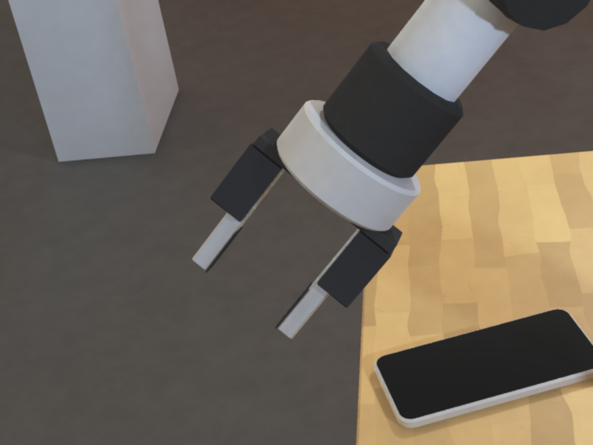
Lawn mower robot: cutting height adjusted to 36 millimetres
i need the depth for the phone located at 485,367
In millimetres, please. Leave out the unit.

774

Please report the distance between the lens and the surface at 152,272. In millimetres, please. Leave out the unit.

2248

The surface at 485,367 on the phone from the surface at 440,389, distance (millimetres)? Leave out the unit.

39

